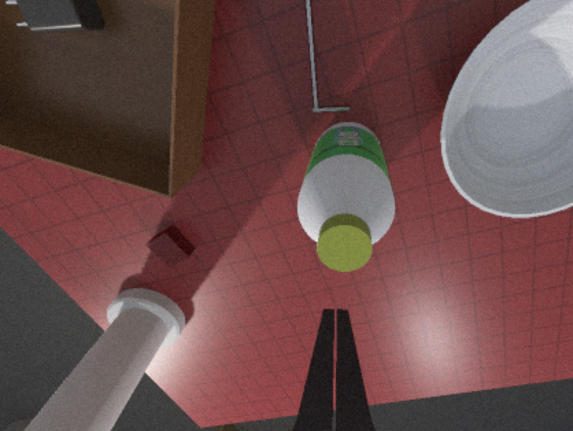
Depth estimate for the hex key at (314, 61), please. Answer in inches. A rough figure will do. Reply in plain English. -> Seen from the camera, the hex key at (314, 61) lies at a depth of 11 inches.
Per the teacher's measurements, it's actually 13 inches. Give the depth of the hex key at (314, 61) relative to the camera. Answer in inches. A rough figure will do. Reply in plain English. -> The distance from the camera to the hex key at (314, 61) is 13 inches.
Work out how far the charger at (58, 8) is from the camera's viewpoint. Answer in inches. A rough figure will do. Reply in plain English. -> The charger at (58, 8) has a depth from the camera of 13 inches.
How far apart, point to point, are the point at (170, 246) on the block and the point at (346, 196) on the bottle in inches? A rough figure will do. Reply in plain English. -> Between the point at (170, 246) on the block and the point at (346, 196) on the bottle, the distance is 11 inches.
